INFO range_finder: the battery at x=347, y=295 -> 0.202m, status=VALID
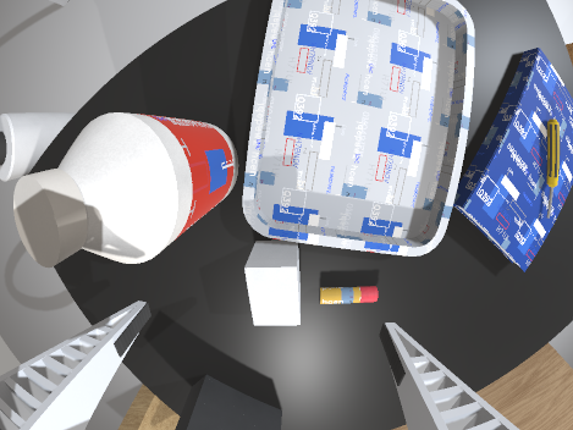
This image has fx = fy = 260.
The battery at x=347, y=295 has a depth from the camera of 0.202m.
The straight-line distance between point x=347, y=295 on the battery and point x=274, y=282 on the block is 0.073m.
